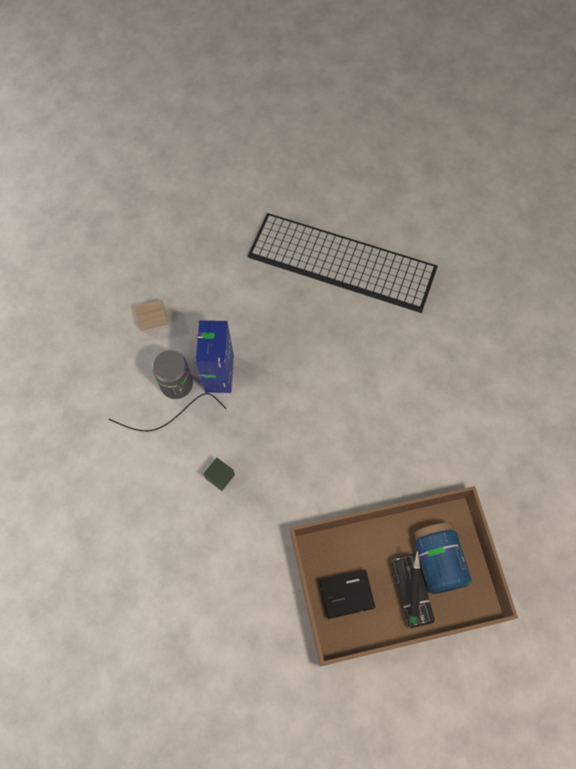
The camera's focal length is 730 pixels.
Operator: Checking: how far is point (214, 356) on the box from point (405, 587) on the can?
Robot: ~59 centimeters
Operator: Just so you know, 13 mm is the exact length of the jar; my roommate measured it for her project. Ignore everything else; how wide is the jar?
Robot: ~8 centimeters
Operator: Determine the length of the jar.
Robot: It looks closer to 13 centimeters, so I'd double-check that 13 mm.
